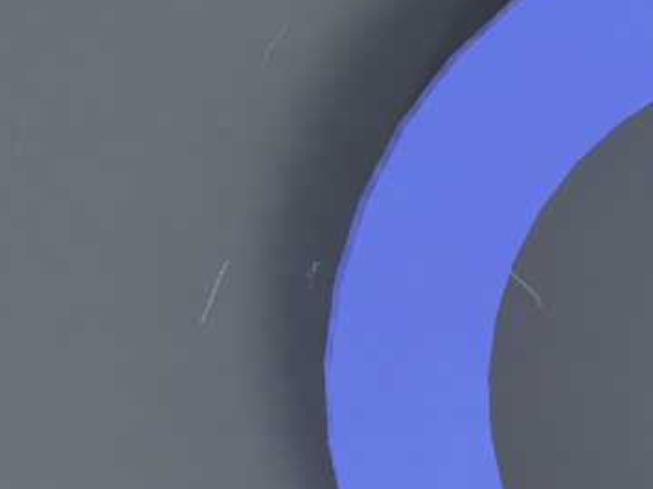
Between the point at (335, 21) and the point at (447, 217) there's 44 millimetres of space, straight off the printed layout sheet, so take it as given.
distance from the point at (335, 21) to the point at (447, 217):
44 millimetres.
